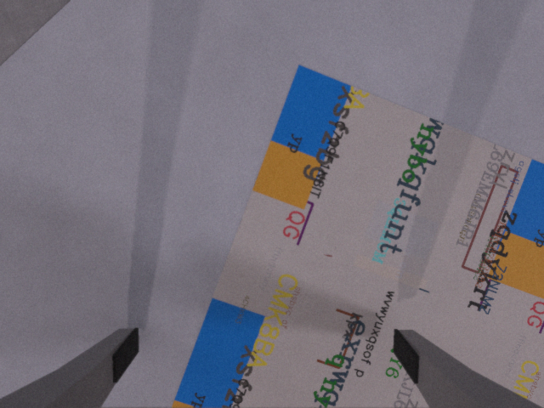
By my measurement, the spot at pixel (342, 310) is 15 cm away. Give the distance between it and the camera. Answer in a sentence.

The camera is 15 cm from the spot at pixel (342, 310).

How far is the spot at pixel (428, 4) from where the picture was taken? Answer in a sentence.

The depth is 14.6 cm.

